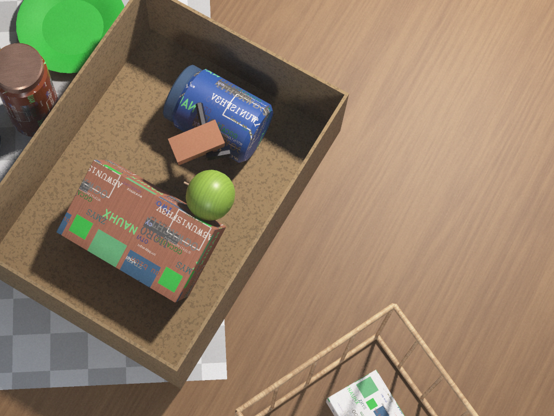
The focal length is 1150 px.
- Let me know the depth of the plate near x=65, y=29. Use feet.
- ~5.1ft.
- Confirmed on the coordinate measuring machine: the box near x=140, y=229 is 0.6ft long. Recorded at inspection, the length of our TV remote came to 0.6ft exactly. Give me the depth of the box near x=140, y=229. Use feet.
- ~4.6ft.
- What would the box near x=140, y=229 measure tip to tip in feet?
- 0.6ft.
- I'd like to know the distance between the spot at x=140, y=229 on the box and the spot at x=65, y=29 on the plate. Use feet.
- ~1.1ft.
